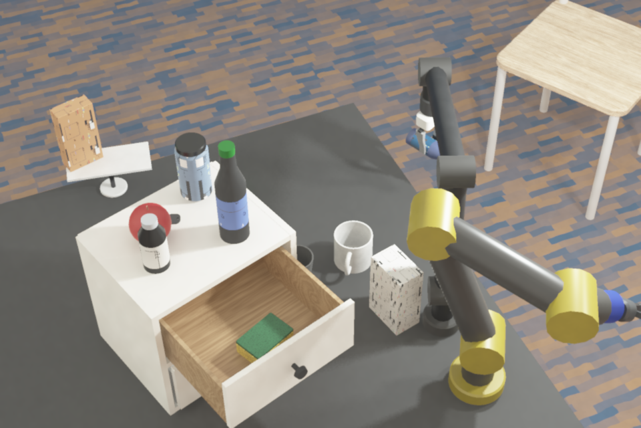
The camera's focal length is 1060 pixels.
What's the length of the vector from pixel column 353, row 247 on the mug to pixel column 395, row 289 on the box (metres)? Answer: 0.3 m
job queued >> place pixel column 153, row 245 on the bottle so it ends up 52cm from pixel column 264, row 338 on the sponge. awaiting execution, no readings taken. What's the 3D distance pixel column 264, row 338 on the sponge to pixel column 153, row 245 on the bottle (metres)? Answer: 0.28 m
